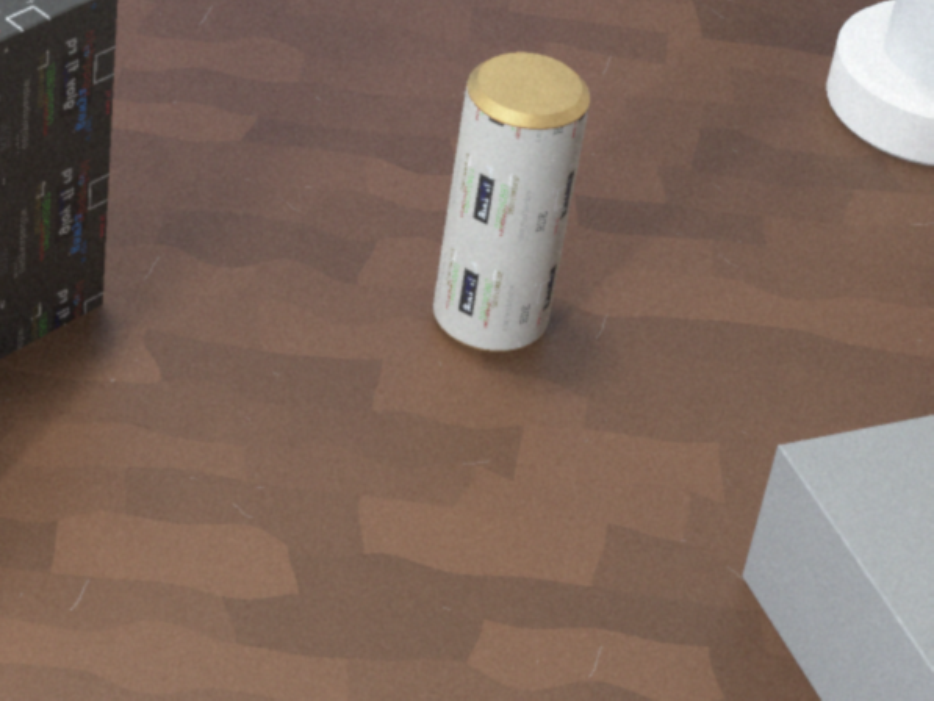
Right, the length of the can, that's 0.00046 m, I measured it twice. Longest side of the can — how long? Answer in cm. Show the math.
0.00046 m can't be right, so I'll go by the picture.
Depth ~ 121.3 cm
Opposite edges: (479, 350), (536, 53)
Size in pixels = sqrt((536 - 479)**2 + (350 - 53)**2) = 302 px
Focal length ~ 2750 px
True size = depth * size in pixels / focal length = 121.3 * 302 / 2750 = 13.3 cm
